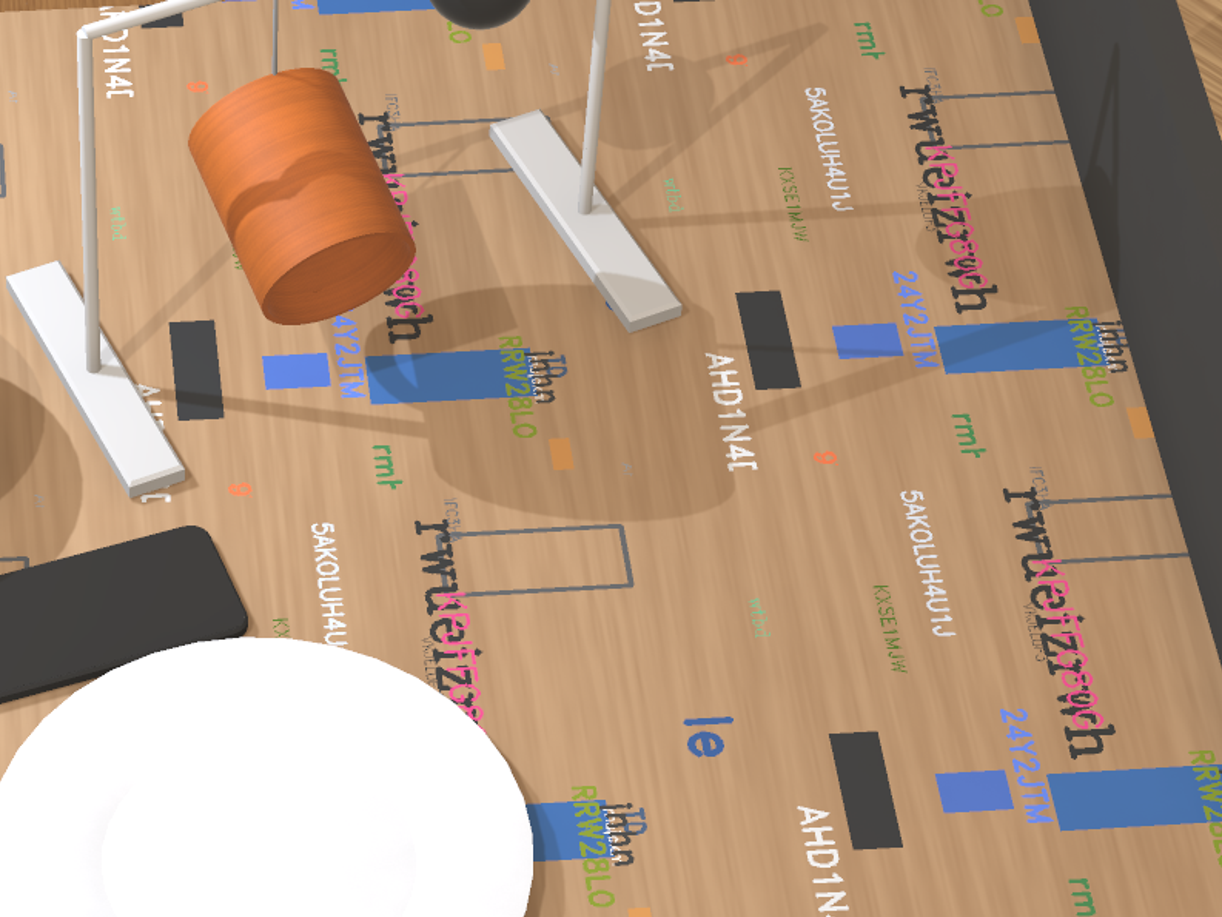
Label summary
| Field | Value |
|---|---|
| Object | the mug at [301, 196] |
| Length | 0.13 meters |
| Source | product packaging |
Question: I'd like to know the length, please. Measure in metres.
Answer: 0.13 meters

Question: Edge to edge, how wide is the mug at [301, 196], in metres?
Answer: 0.08 meters

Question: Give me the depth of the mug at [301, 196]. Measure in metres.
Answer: 2.17 meters

